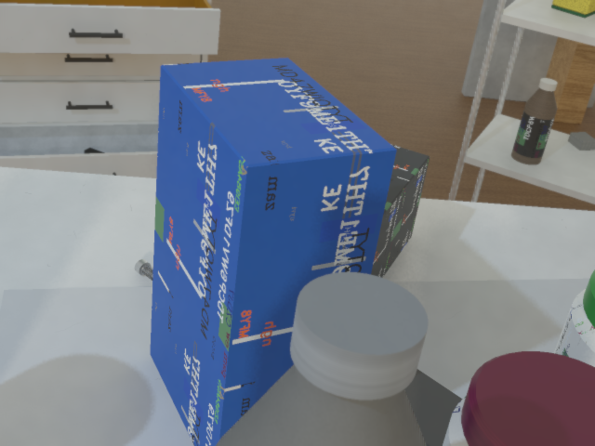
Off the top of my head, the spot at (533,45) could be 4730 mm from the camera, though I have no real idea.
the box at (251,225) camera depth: 307 mm
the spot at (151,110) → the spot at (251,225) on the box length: 1886 mm
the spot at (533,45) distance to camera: 3215 mm
